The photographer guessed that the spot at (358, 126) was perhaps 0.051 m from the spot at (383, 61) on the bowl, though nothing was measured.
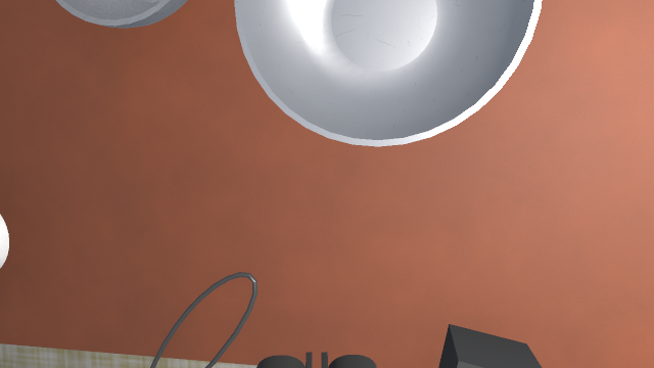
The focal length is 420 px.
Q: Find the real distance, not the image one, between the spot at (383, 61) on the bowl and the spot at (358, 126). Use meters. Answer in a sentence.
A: In the real scene, the spot at (383, 61) on the bowl and the spot at (358, 126) are separated by 0.044 m, point to point.
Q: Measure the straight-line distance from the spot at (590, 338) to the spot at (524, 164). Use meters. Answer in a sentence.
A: The 3D distance between the spot at (590, 338) and the spot at (524, 164) comes to 0.1 m.
